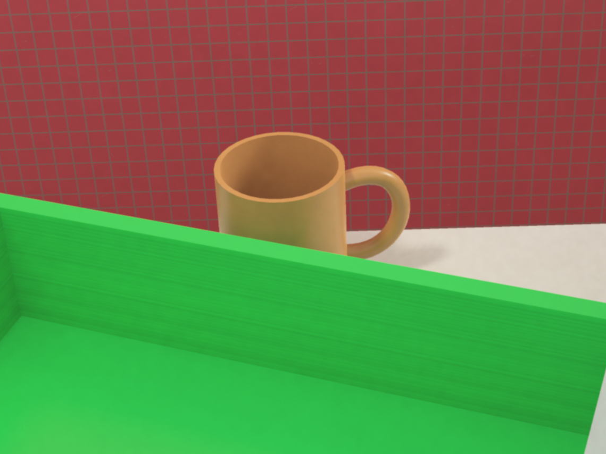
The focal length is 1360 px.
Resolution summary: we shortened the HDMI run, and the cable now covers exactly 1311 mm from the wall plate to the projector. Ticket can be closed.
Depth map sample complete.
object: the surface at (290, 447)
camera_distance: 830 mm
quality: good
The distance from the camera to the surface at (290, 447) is 830 mm.
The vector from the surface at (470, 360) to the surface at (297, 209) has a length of 148 mm.
